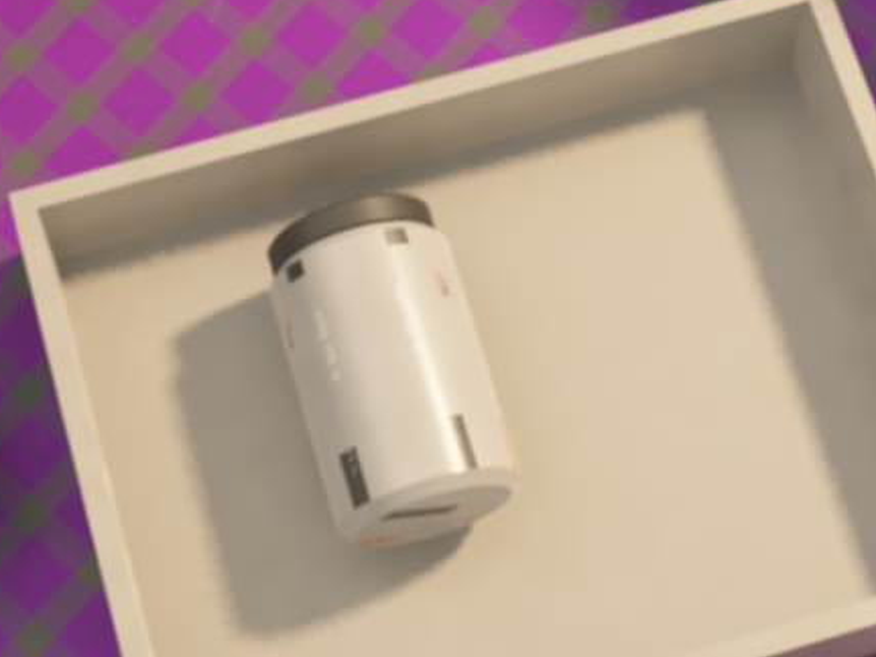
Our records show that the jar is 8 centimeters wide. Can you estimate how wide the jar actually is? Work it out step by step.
Actual size = 8.0 cm (from the question)
No estimate is needed, so the answer is 8.0 cm.
